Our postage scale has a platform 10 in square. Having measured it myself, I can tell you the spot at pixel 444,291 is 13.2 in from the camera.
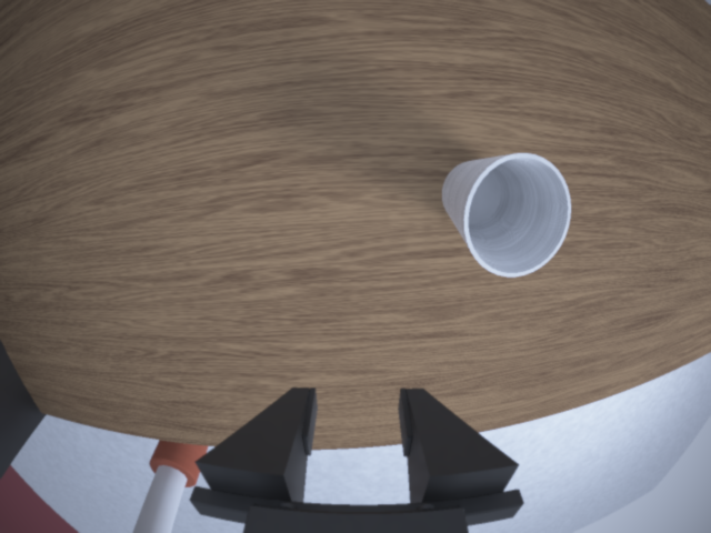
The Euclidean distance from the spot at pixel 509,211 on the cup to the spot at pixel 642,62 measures 11.4 in.
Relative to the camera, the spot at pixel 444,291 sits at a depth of 13.2 in.
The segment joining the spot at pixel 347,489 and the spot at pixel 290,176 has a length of 78.8 in.
